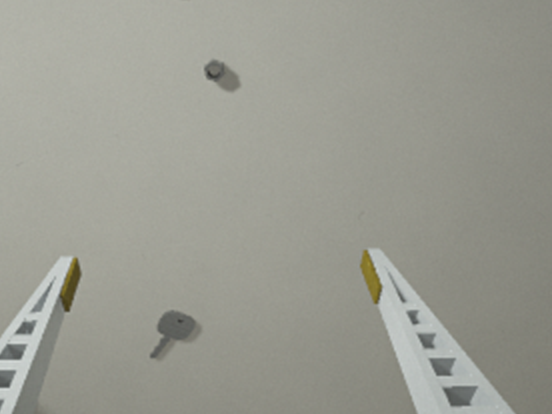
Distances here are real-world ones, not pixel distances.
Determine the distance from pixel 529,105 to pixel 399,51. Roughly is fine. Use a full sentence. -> Measured in 3D, the distance from pixel 529,105 to pixel 399,51 is 8 centimetres.
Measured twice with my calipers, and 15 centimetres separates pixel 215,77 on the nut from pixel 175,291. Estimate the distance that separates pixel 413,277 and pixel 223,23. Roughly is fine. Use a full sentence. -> A string stretched from pixel 413,277 to pixel 223,23 would measure 20 centimetres.
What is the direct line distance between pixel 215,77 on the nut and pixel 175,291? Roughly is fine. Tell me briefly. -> Straight-line distance, pixel 215,77 on the nut to pixel 175,291: 15 centimetres.
